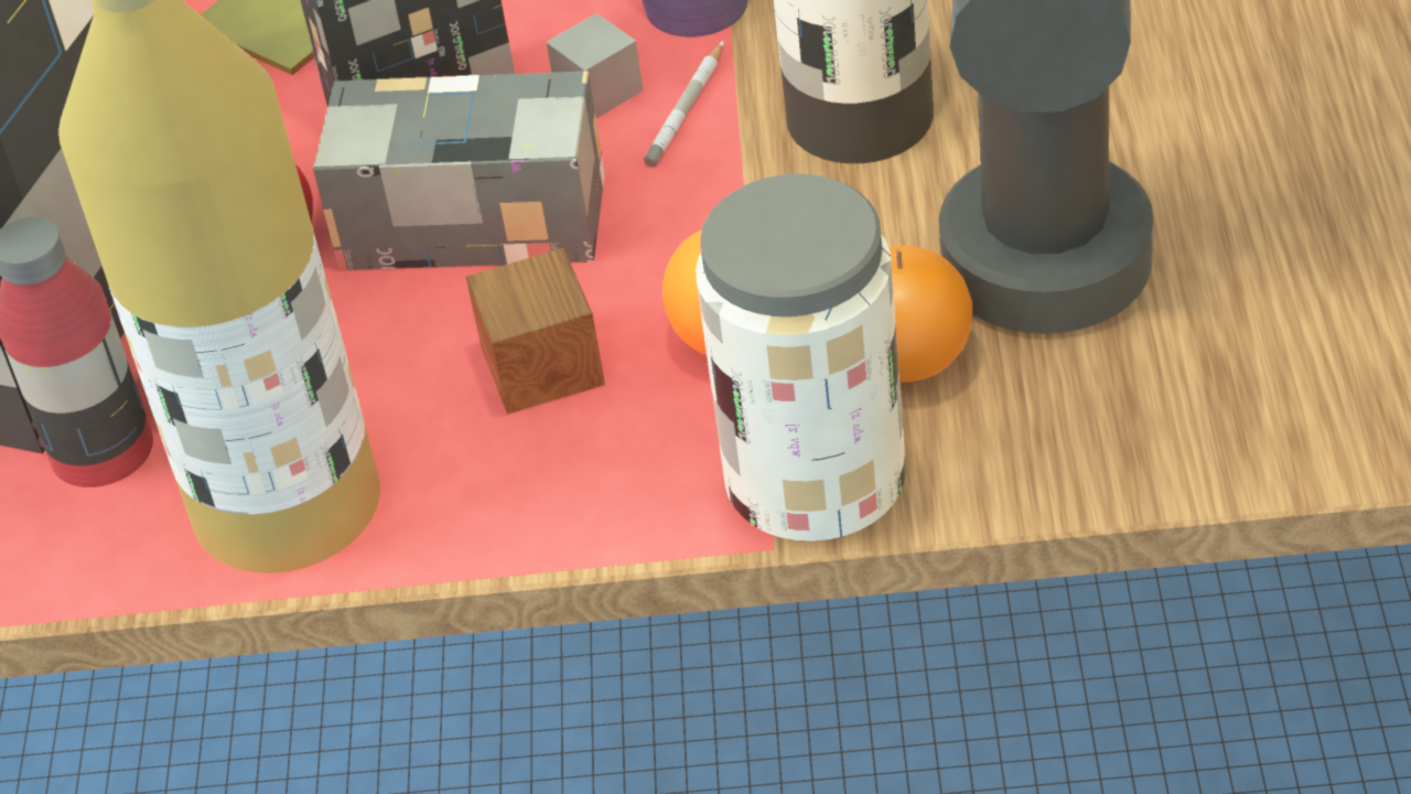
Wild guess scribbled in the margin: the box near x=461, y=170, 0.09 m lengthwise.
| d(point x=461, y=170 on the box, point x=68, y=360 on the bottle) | 0.21 m. |
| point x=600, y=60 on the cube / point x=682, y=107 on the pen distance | 0.05 m. |
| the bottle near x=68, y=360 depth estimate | 1.25 m. |
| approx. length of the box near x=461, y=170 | 0.14 m. |
